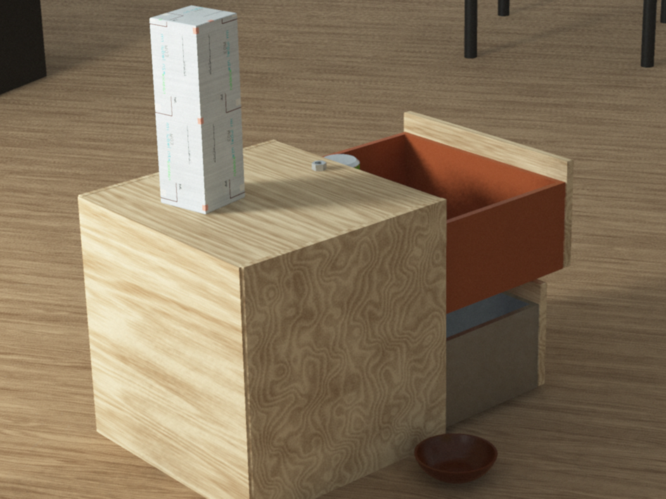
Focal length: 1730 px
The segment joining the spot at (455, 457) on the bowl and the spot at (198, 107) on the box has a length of 53 cm.
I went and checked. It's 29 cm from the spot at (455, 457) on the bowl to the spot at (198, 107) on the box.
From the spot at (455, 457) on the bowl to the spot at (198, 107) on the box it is 29 cm.
